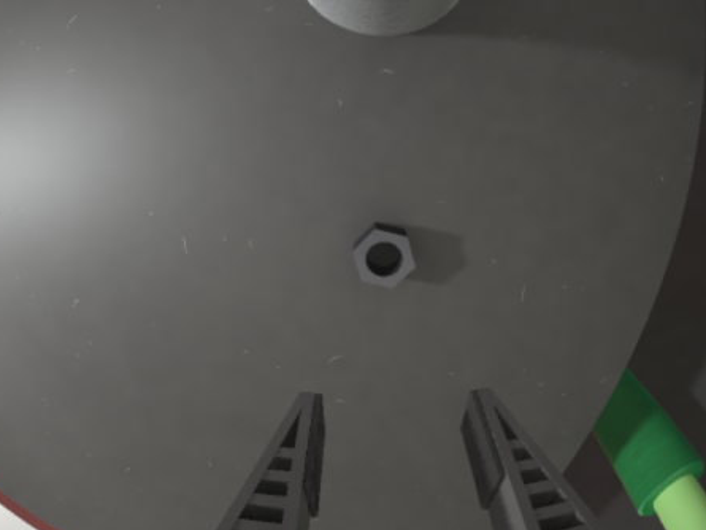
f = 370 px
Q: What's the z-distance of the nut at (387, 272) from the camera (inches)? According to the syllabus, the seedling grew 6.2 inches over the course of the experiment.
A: 6.9
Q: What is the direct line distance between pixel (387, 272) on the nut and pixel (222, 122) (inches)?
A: 4.2
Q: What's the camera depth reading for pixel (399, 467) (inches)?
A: 9.3
